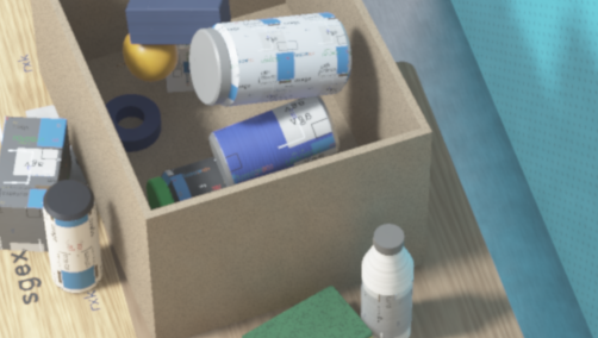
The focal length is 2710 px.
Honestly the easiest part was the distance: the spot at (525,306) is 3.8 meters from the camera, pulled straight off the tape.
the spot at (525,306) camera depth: 3.8 meters
